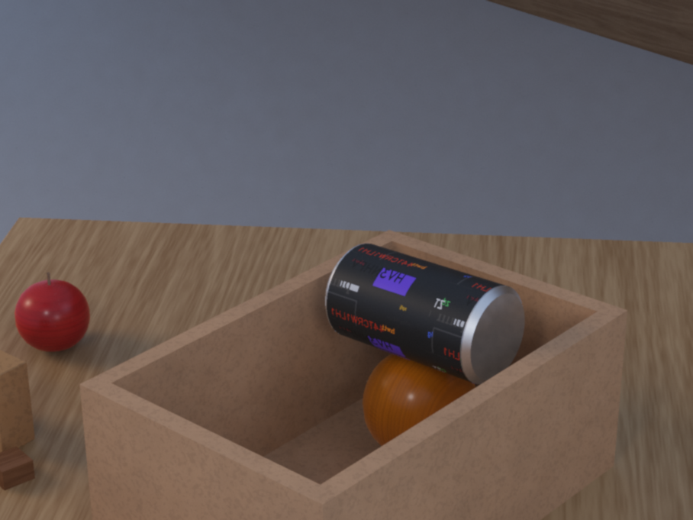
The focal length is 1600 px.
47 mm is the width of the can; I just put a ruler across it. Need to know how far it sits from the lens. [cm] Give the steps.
Actual span ≈ 4.7 cm, as given
Endpoints: (408, 359), (440, 265)
Span in pixels = √((440 - 408)² + (359 - 265)²) = 99 px
Depth = focal length × actual span / span in pixels = 1600 × 4.7 / 99 = 76.0 cm
